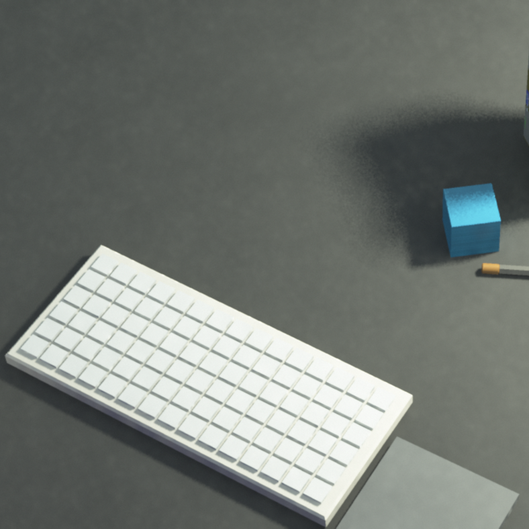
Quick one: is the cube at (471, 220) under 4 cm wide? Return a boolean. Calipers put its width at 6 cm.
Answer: false
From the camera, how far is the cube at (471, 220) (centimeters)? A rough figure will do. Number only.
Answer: 200
